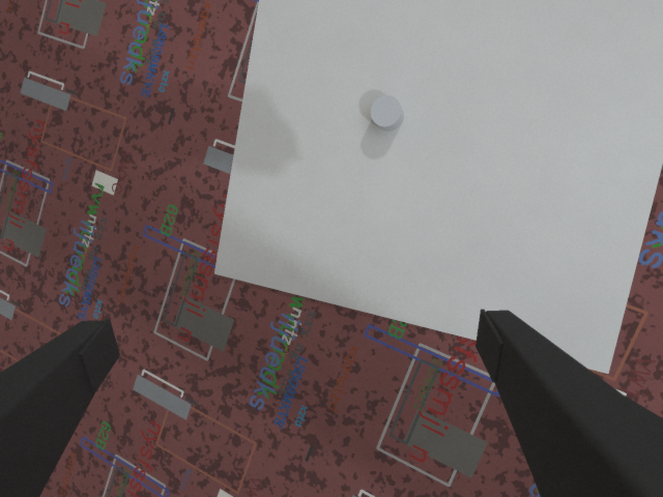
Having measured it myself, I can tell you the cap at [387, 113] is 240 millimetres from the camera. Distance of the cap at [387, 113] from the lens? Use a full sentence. The cap at [387, 113] sits 240 millimetres from the camera.
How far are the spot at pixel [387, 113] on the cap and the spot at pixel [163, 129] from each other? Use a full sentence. Between the spot at pixel [387, 113] on the cap and the spot at pixel [163, 129], the distance is 155 millimetres.
